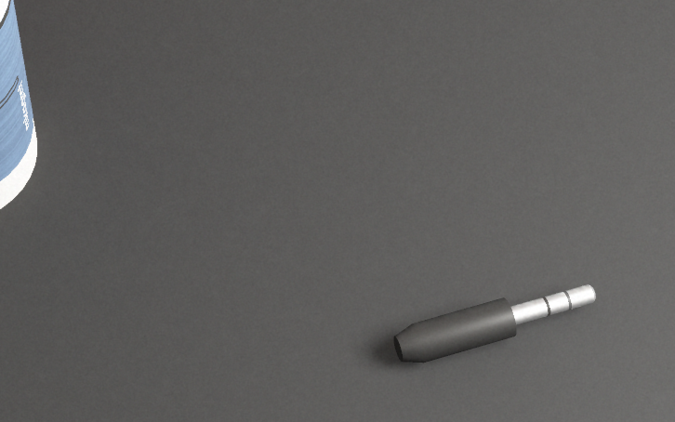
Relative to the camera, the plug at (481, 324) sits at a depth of 63 cm.
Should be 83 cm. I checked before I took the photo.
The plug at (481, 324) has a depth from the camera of 83 cm.
